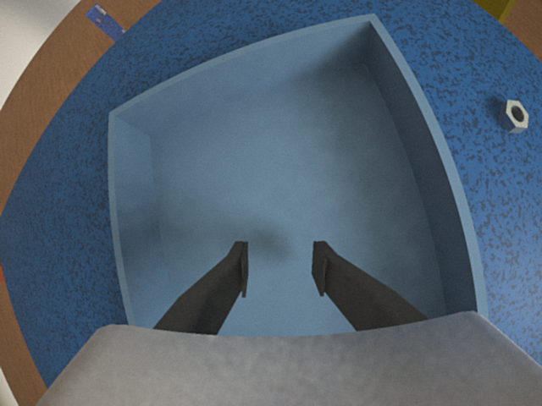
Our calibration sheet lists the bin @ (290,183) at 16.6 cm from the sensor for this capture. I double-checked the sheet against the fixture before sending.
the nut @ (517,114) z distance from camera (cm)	13
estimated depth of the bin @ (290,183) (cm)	16.6
